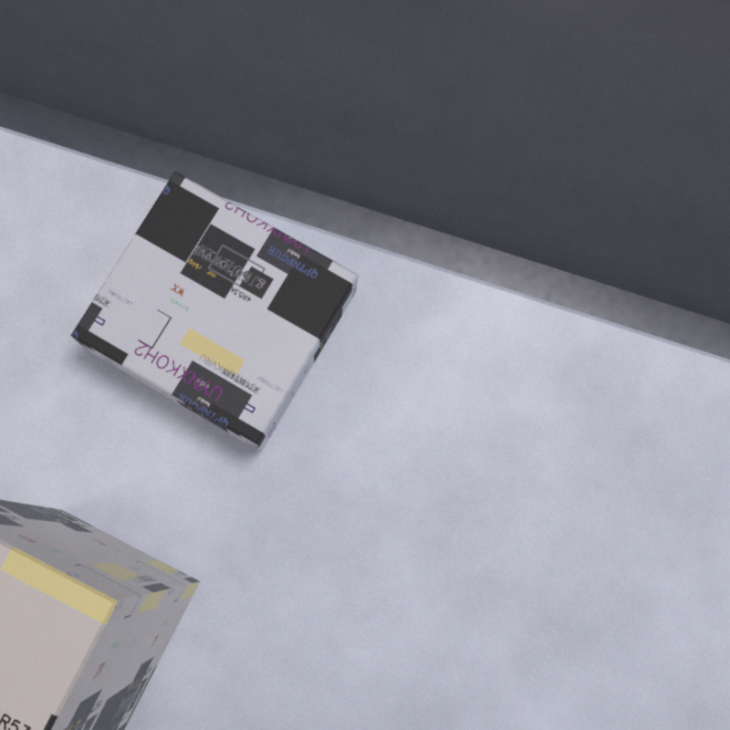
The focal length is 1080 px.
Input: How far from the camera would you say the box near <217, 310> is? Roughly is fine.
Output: about 0.4 m
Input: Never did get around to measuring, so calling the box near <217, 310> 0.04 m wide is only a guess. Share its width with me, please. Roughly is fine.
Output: about 0.08 m
